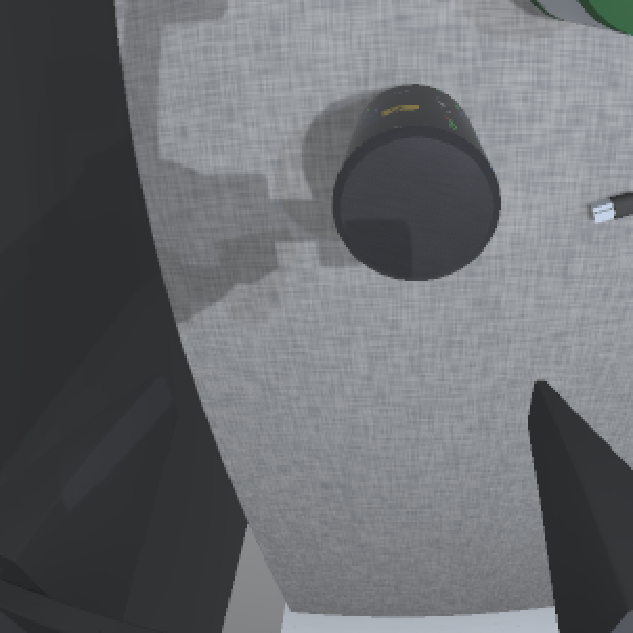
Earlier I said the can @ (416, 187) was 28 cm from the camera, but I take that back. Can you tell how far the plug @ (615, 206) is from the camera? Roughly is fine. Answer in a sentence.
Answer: Its depth is about 29 cm.
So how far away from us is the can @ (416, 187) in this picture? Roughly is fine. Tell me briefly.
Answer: About 21 cm from the camera.
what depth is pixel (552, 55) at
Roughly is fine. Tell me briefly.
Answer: 26 cm from the camera.
